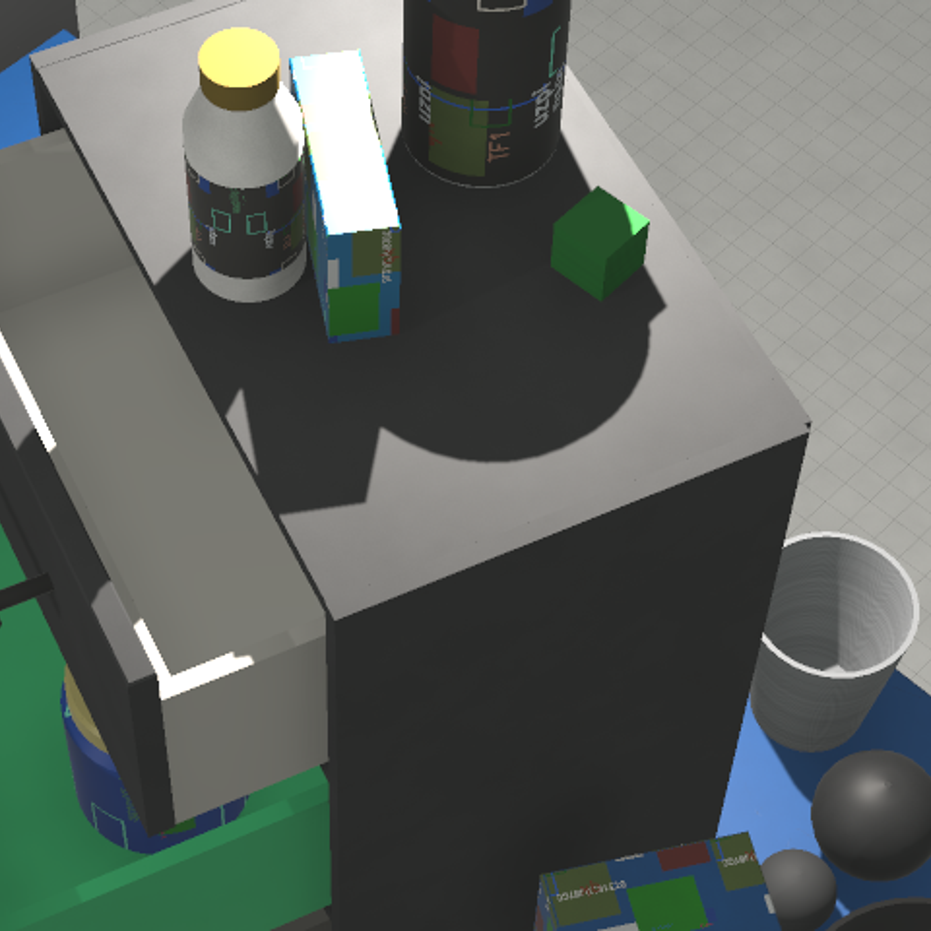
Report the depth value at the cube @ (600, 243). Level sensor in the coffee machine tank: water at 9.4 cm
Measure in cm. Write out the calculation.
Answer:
Real size ≈ 3.7 cm
Endpoints: (563, 217), (636, 269)
Size in the image = √((636 - 563)² + (269 - 217)²) = 90 px
Focal length ≈ 2740 px
Depth = focal length × real size / size in the image = 2740 × 3.7 / 90 = 112.6 cm
